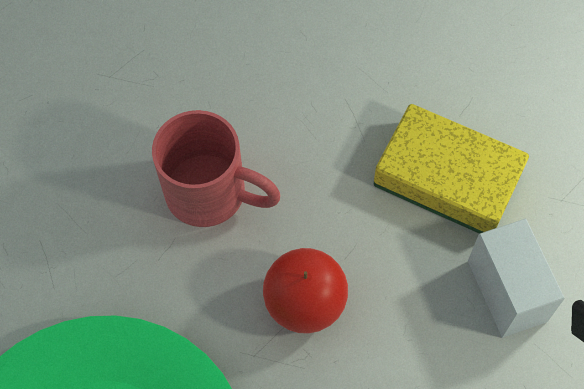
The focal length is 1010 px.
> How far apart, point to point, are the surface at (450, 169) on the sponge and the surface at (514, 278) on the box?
~11.5 centimetres
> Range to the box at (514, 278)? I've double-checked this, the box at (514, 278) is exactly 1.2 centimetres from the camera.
Roughly 76.6 centimetres. The 1.2 centimetres figure must have the wrong number or unit.
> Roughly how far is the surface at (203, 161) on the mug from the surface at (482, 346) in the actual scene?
~28.2 centimetres
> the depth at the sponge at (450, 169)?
~83.4 centimetres
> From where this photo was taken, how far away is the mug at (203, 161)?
~87.3 centimetres
